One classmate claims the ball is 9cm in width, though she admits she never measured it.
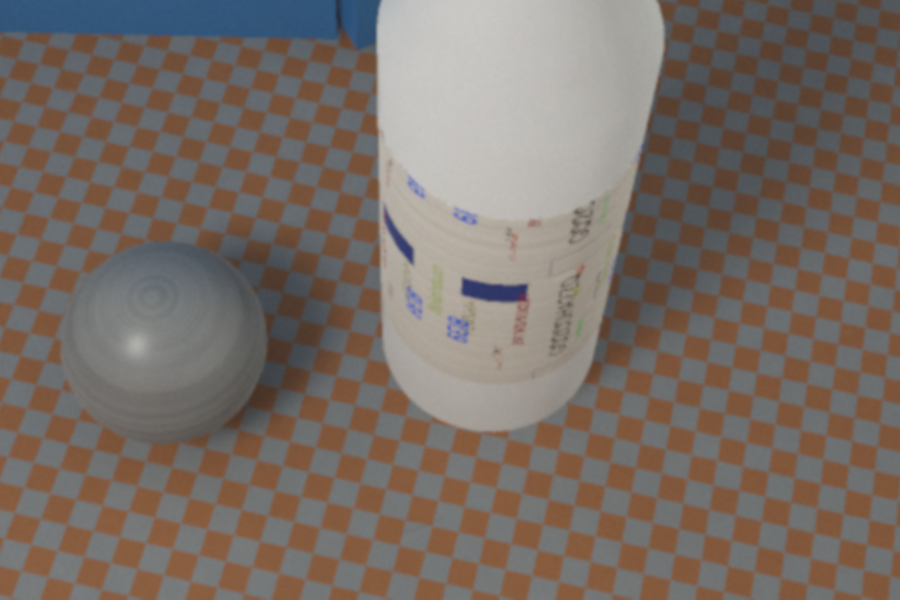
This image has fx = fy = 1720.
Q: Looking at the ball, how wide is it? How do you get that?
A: Depth ≈ 55.4 cm
Opposite edges: (61, 342), (266, 342)
Size in pixels = 266 - 61 = 205 px
Real size = depth × size in pixels / focal length = 55.4 × 205 / 1720 = 6.6 cm
